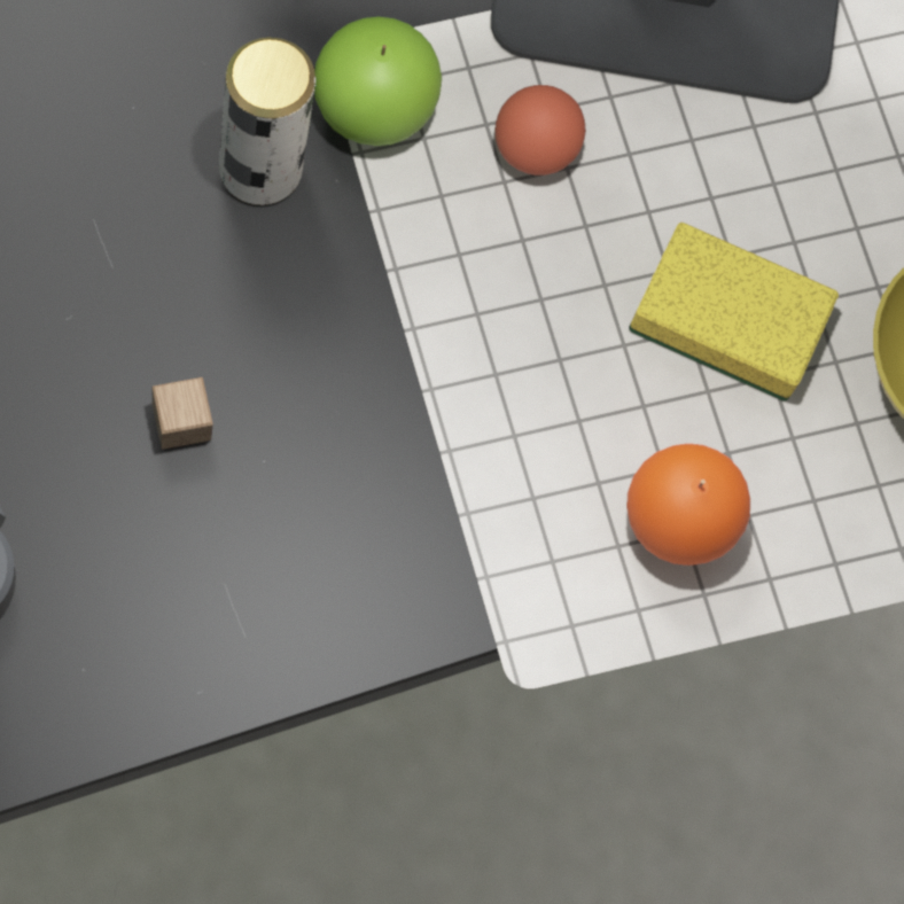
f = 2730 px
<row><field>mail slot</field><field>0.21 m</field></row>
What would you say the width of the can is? Approx. 0.05 m.
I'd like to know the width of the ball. Approx. 0.06 m.
